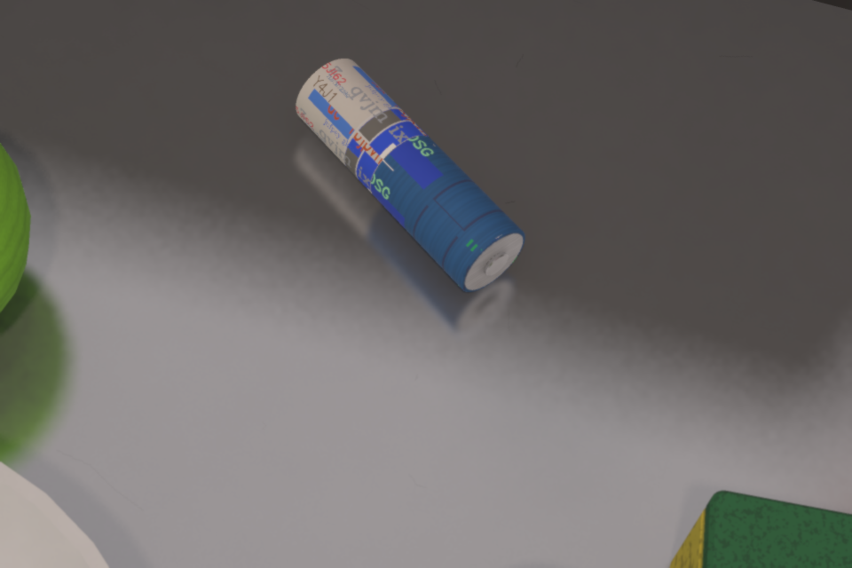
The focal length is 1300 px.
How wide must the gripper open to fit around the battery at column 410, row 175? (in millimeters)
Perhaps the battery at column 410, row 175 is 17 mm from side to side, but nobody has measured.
Approx. 20 mm
